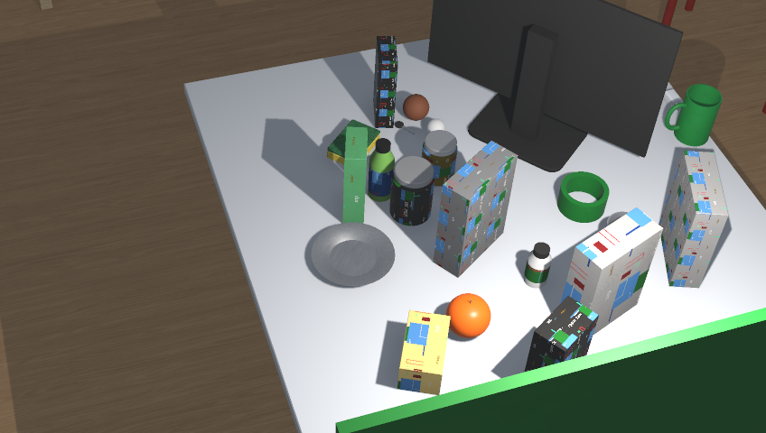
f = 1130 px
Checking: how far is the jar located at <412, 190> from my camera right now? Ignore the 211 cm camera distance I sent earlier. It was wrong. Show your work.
Actual size ≈ 13.8 cm
Edges: (409, 225), (414, 156)
Apparent size = √((414 − 409)² + (225 − 156)²) = 69 px
Depth = focal length × actual size / apparent size = 1130 × 13.8 / 69 = 226.0 cm
